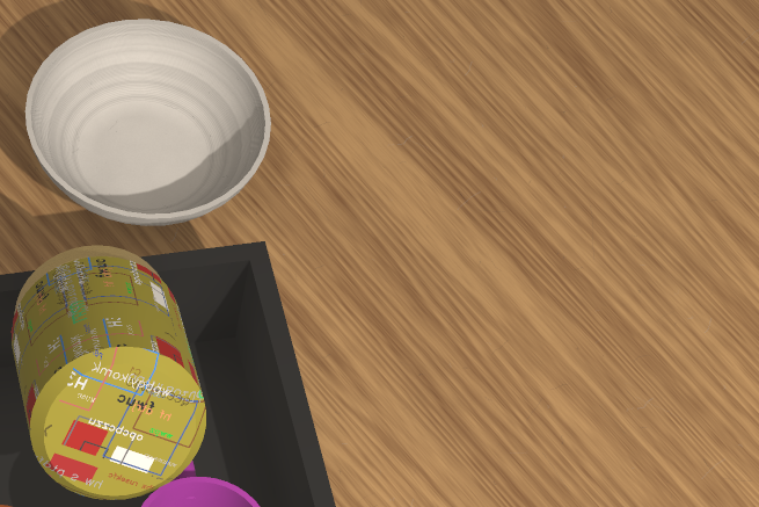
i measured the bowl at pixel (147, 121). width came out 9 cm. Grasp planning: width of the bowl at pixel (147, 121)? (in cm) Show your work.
Real size = 9.0 cm (from the question)
There's nothing to calculate: the width is 9.0 cm.
